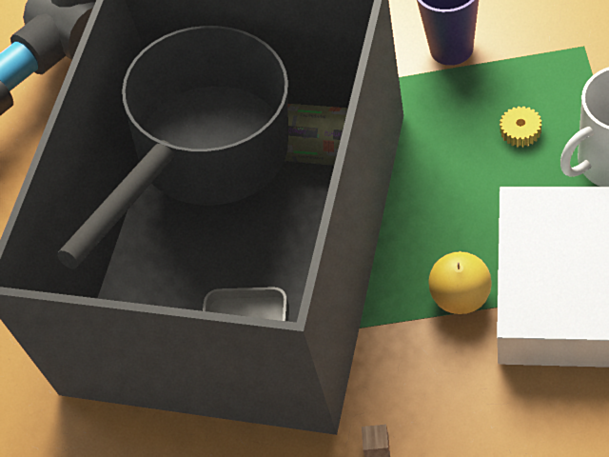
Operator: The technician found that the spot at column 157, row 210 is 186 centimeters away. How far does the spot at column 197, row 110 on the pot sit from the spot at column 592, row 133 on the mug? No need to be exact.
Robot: It comes to 59 centimeters.
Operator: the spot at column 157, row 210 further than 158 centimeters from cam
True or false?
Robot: true
